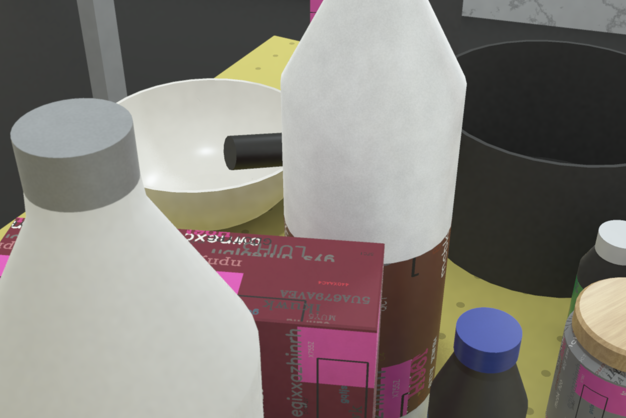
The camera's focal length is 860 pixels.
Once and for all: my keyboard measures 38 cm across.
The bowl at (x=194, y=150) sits 77 cm from the camera.
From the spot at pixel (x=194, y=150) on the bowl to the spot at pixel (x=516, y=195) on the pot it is 31 cm.
